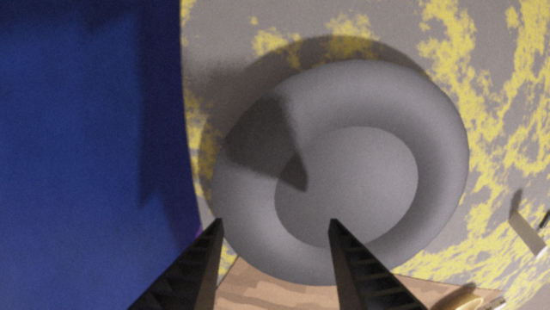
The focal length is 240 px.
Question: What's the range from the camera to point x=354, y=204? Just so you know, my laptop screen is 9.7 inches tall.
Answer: The distance between the lens and point x=354, y=204 is 6.4 inches.

